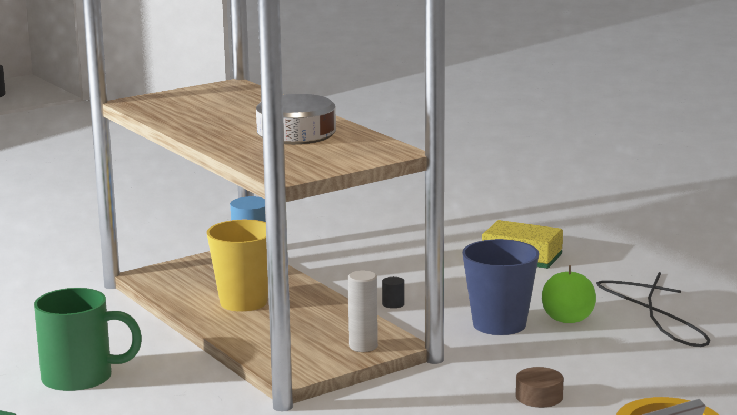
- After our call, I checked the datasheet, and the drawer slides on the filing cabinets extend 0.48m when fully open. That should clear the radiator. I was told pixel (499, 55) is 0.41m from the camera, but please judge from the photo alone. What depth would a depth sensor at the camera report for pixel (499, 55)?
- Close to 2.95m.
